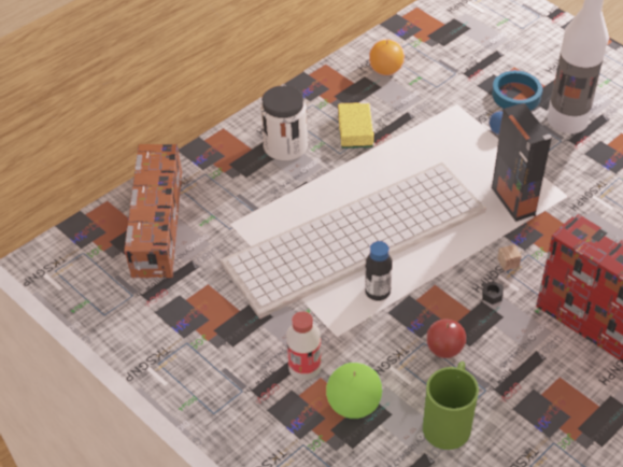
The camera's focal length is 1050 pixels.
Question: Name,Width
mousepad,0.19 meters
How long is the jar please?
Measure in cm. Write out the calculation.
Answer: Depth ≈ 179.9 cm
Edge pixels: (282, 85), (285, 159)
Span in pixels = √((285 - 282)² + (159 - 85)²) = 74 px
Real span = depth · span in pixels / focal length = 179.9 · 74 / 1050 = 12.7 cm
